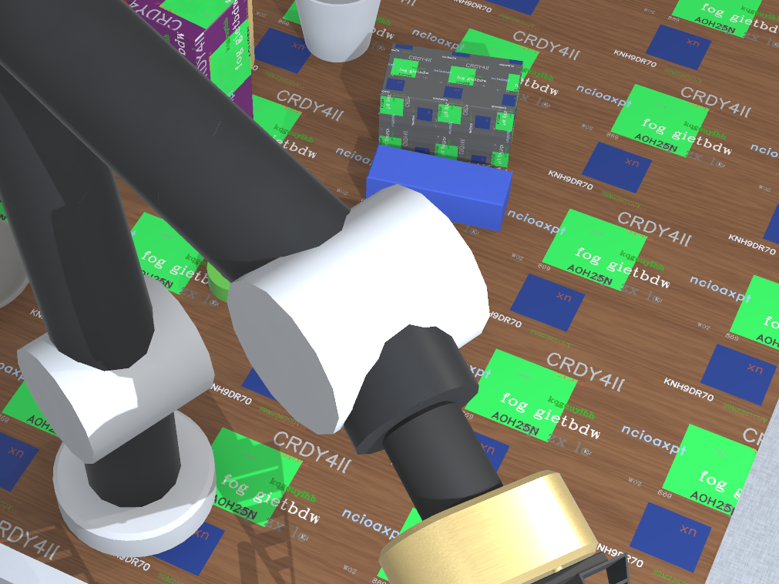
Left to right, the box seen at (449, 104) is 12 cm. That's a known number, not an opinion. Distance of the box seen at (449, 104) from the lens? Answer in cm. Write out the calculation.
Real size = 12.0 cm (given)
Edge pixels: (380, 95), (515, 114)
Size in pixels = √((515 - 380)² + (114 - 95)²) = 136 px
Focal length ≈ 1690 px
Distance from the camera = focal length × real size / size in pixels = 1690 × 12.0 / 136 = 149.1 cm
